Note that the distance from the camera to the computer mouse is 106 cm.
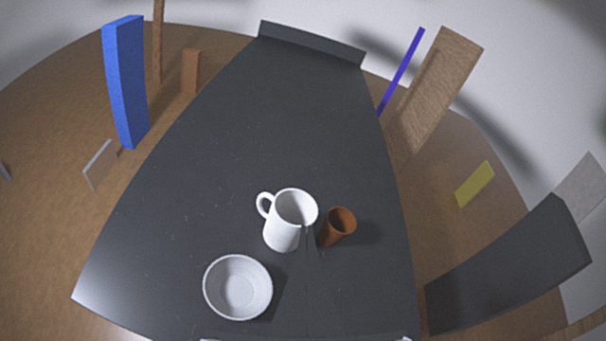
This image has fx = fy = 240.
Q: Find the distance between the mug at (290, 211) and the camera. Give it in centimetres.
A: about 52 cm
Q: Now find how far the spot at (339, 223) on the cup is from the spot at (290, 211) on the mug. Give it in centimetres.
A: about 11 cm
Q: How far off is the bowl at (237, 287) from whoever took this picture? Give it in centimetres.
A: about 40 cm
